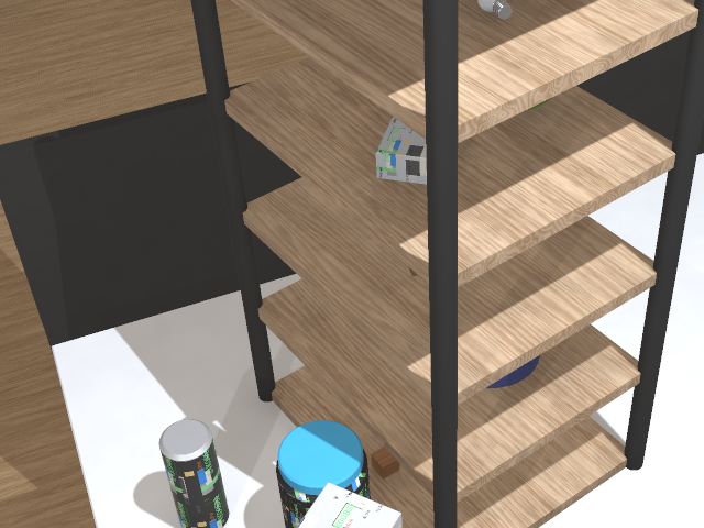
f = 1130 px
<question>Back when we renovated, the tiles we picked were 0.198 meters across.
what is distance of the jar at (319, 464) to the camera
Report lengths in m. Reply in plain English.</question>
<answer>About 1.063 meters from the camera.</answer>
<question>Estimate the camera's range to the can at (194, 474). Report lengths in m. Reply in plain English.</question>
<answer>I'd estimate 1.115 meters.</answer>
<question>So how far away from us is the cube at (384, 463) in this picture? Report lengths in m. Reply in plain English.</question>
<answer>It's 1.198 meters away.</answer>
